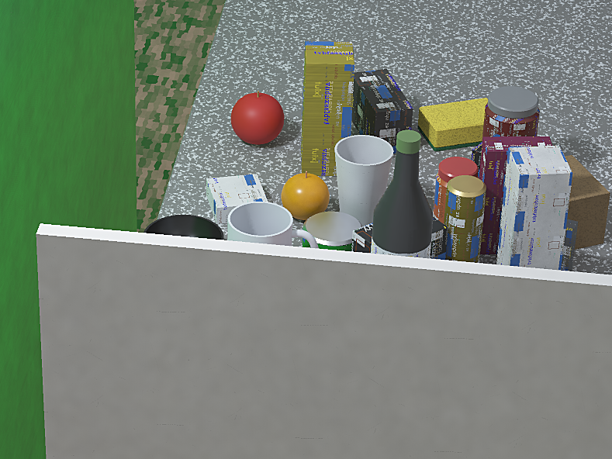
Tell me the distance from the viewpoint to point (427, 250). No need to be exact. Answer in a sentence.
That's 9 ft.
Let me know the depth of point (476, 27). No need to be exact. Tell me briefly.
Depth: 11 ft.
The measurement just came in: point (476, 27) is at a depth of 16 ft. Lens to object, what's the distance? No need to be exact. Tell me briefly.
According to the information above, 16 ft.
